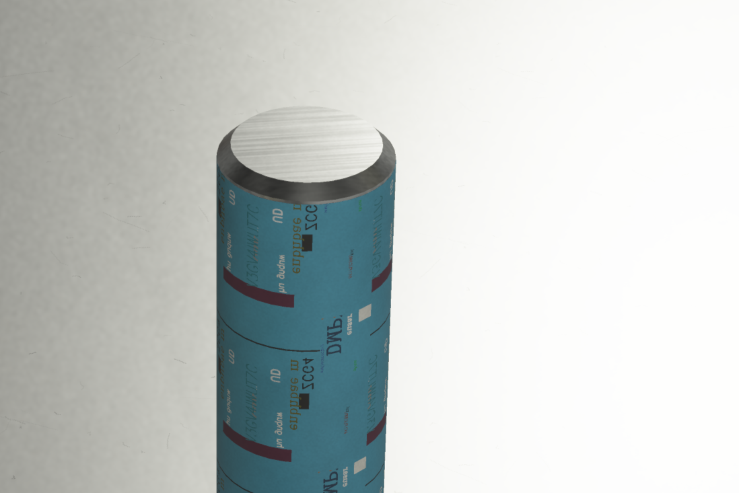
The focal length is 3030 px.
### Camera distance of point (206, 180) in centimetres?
113.3 cm

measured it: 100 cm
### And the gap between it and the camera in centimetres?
100 cm

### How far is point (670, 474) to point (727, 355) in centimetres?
6.6 cm

